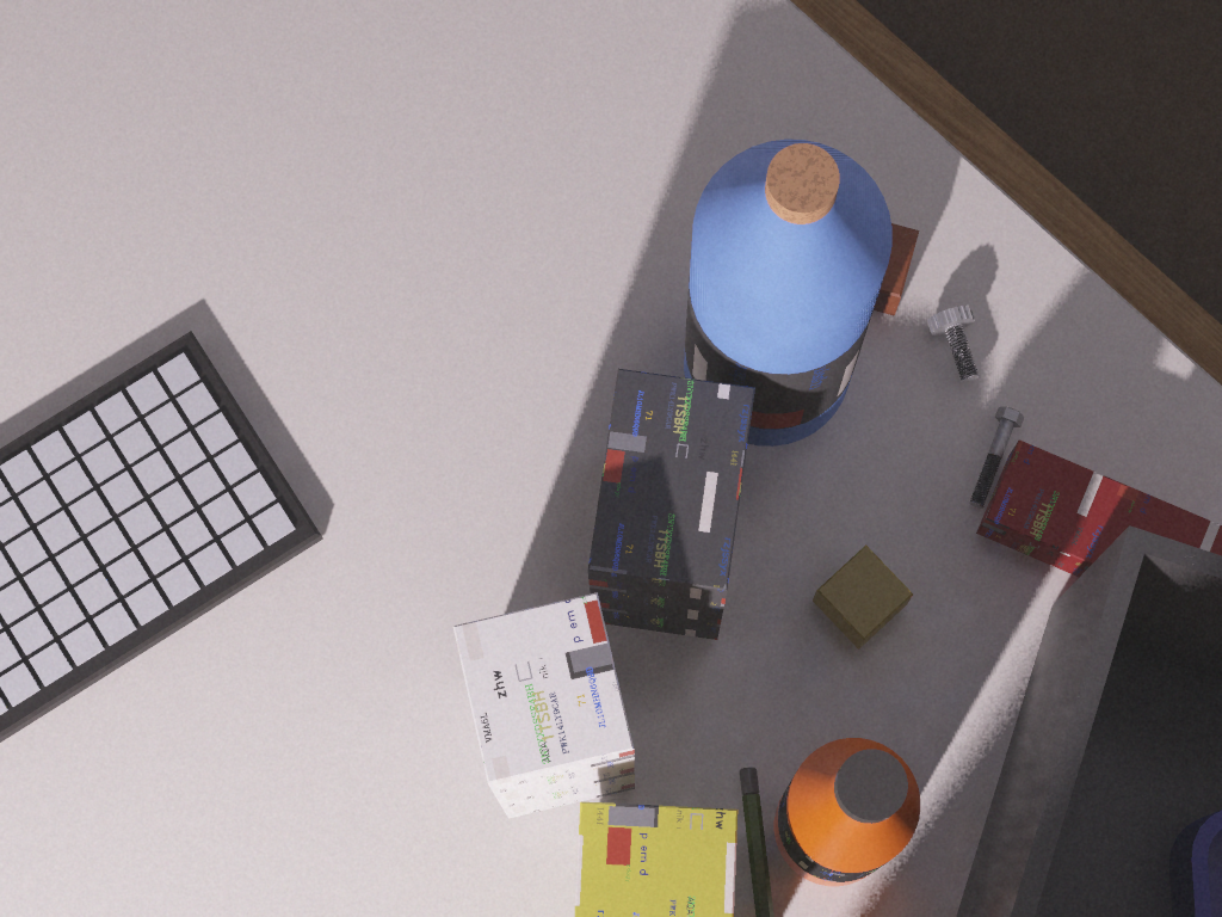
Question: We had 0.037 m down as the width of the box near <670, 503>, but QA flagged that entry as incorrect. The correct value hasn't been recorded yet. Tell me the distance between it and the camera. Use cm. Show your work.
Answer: True span: about 6.4 cm
Opposite edges: (600, 494), (737, 513)
Span in the image = sqrt((737 - 600)^2 + (513 - 494)^2) = 138 px
Focal length: about 2650 px
Distance from the camera = focal length * true span / span in the image = 2650 * 6.4 / 138 = 122.9 cm
